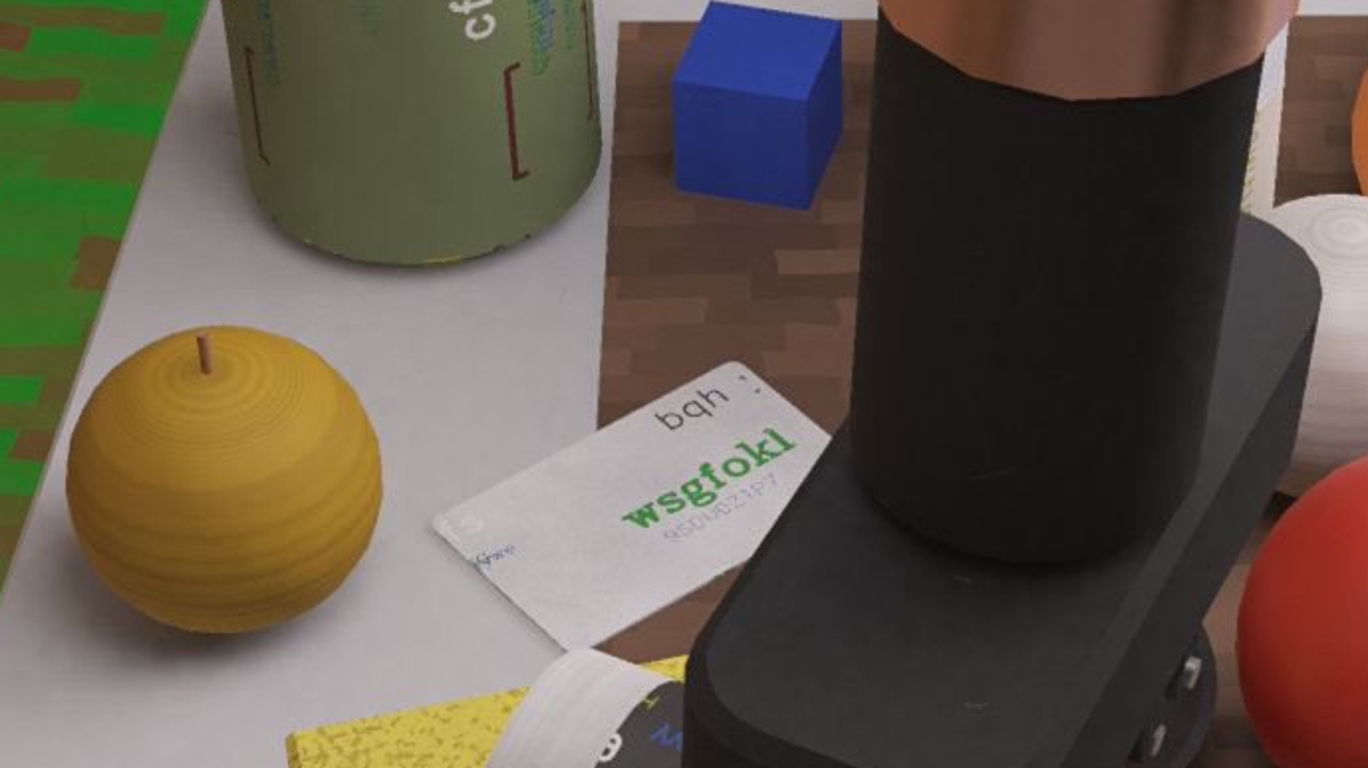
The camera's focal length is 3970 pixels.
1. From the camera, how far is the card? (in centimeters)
87.6
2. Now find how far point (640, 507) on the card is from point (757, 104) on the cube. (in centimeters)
11.4
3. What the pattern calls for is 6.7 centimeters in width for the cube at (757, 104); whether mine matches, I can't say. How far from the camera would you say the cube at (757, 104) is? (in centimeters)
93.1
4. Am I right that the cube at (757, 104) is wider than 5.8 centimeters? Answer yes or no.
no
